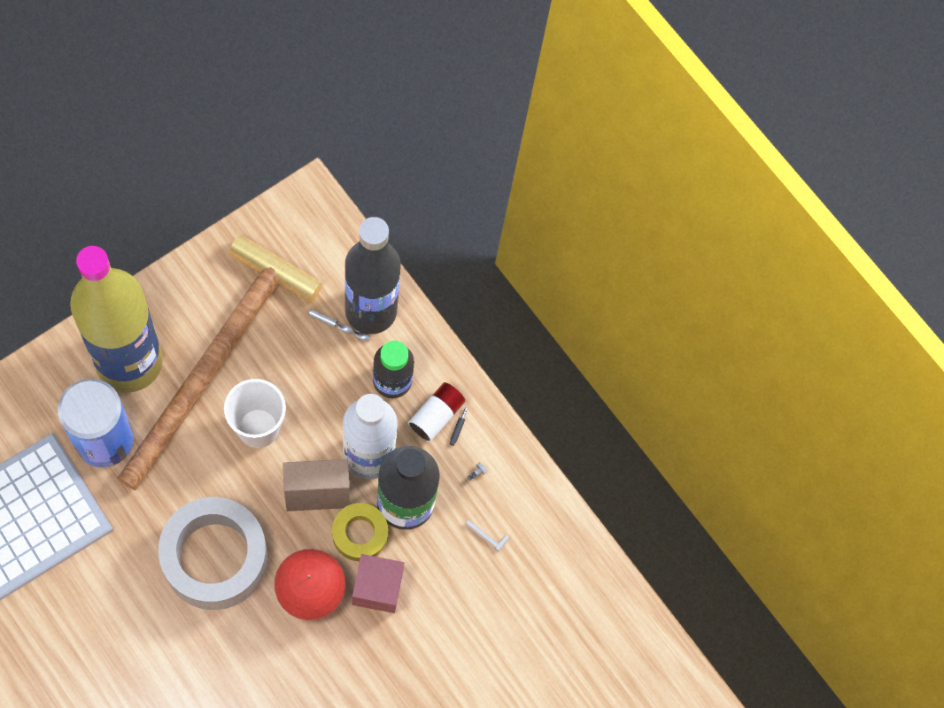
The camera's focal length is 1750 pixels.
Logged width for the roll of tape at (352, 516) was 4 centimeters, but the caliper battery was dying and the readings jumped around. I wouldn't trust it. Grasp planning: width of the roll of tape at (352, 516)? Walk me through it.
Distance from the camera ≈ 190.4 cm
Edges: (332, 531), (387, 531)
Size in the image = 387 − 332 = 55 px
Physical size = distance from the camera × size in the image / focal length = 190.4 × 55 / 1750 = 6.0 cm
